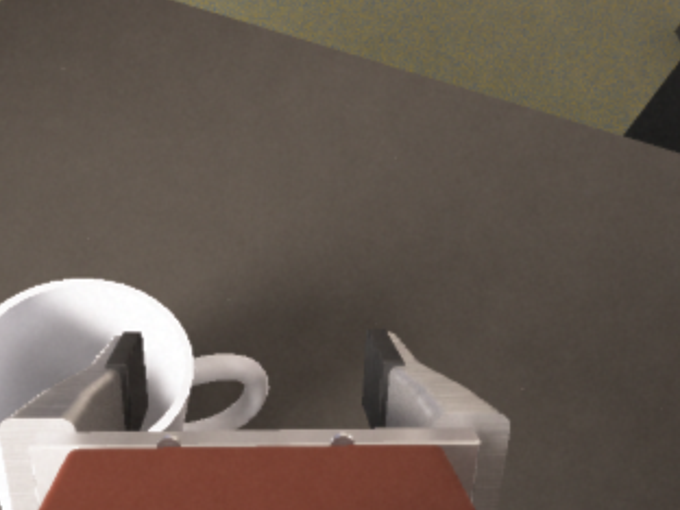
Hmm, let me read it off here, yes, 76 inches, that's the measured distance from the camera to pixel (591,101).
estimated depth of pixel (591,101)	76 inches.
